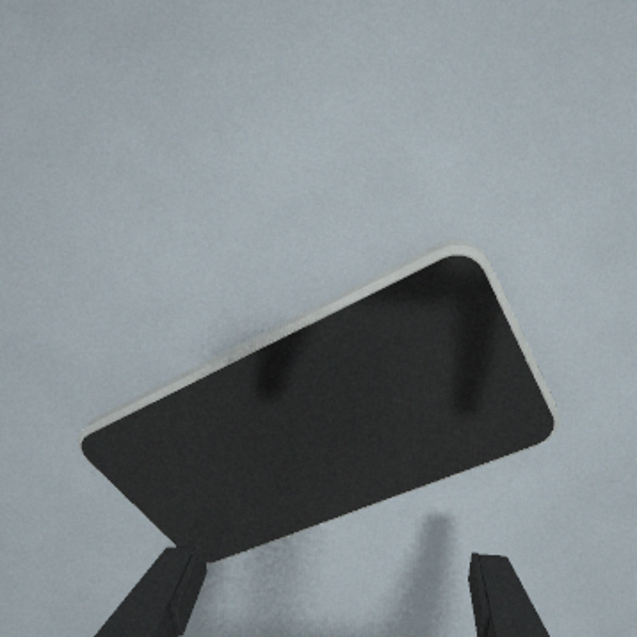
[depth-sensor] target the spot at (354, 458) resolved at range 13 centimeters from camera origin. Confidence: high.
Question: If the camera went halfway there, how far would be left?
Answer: 6.5 centimeters

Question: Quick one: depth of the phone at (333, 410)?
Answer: about 12.5 centimeters

